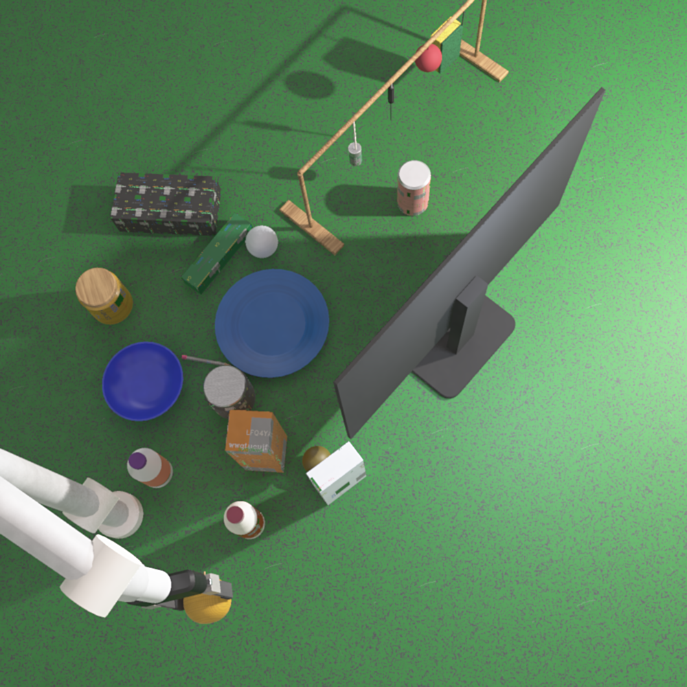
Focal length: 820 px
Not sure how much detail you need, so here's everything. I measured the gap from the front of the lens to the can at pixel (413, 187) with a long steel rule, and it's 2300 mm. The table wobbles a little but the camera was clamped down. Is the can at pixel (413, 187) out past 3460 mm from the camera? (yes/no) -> No.
